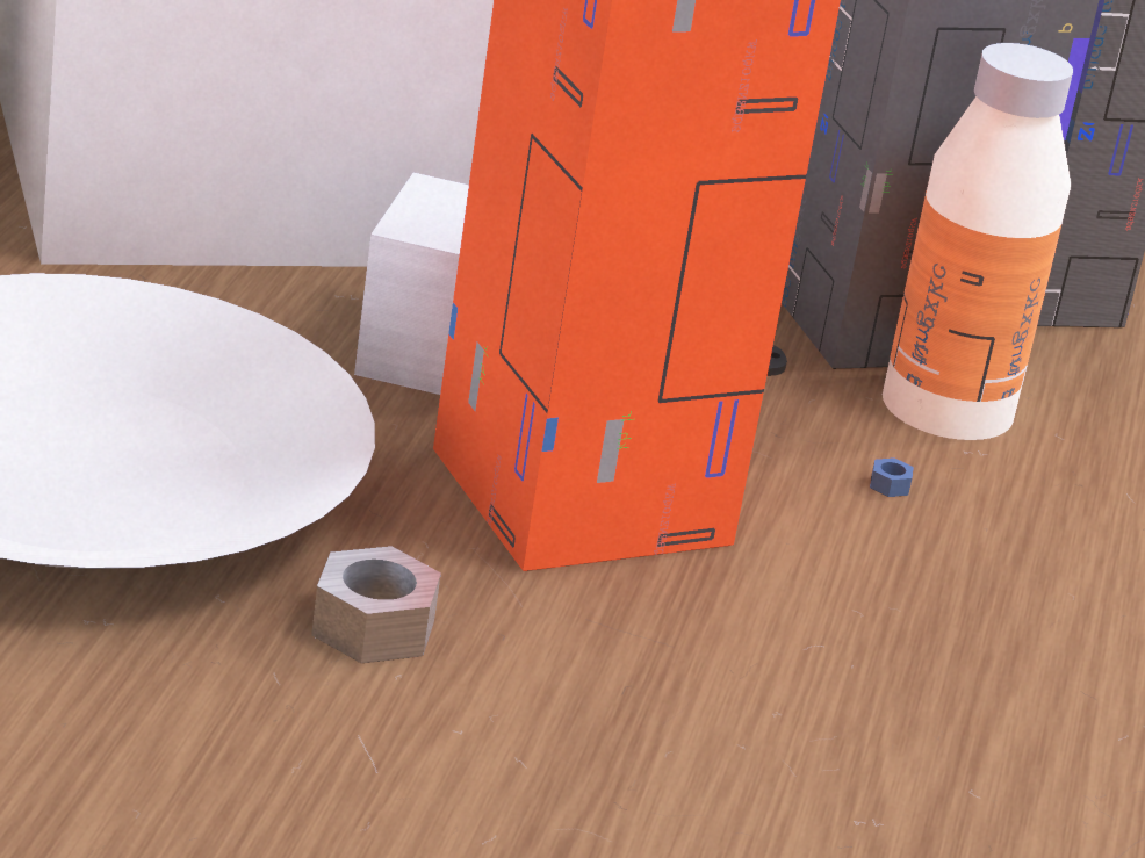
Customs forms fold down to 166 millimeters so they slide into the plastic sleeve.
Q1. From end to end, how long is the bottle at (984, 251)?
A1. Approximately 134 millimeters.

